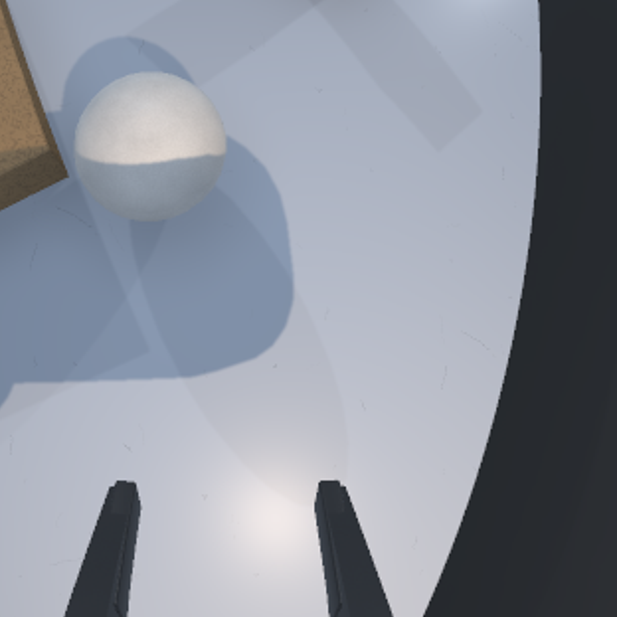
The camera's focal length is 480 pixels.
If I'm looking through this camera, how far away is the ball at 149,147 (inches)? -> 6.4
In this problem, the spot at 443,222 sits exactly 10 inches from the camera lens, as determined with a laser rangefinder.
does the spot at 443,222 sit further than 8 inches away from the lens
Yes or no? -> Yes
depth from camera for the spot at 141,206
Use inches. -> 6.9
